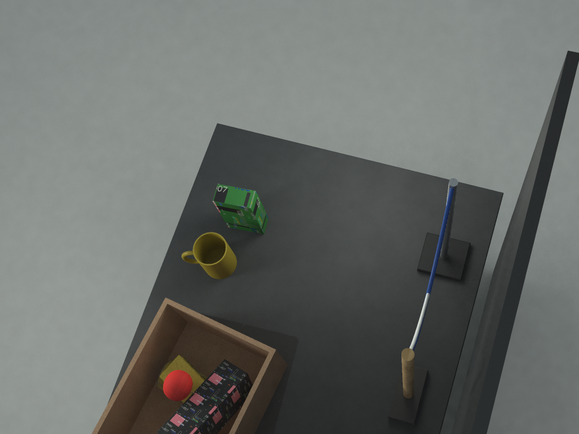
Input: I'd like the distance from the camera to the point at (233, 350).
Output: Looks like 1.79 m.
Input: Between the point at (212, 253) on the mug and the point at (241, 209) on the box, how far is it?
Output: Approximately 0.18 m.
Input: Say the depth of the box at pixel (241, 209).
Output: It's 1.75 m away.
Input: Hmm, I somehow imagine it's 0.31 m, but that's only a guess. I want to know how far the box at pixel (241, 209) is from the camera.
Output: Around 1.75 m.
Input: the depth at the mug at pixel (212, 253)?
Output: Estimated at 1.88 m.
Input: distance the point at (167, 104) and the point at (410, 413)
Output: Estimated: 1.5 m.
